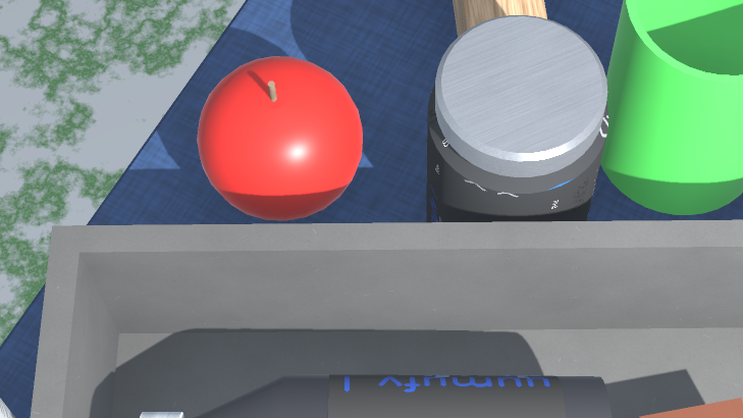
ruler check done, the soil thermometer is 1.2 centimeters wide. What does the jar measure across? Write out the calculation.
Depth ≈ 49.3 cm
Edges: (427, 118), (607, 118)
Apparent size = 607 - 427 = 180 px
Focal length ≈ 1430 px
Physical size = depth × apparent size / focal length = 49.3 × 180 / 1430 = 6.2 cm
